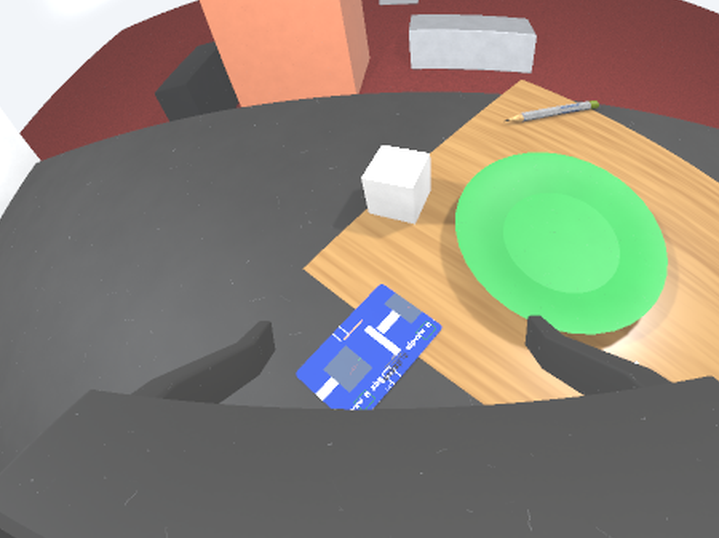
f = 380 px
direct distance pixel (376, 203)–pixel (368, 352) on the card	11.4 centimeters
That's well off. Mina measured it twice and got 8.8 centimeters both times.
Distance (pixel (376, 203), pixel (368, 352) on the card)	8.8 centimeters
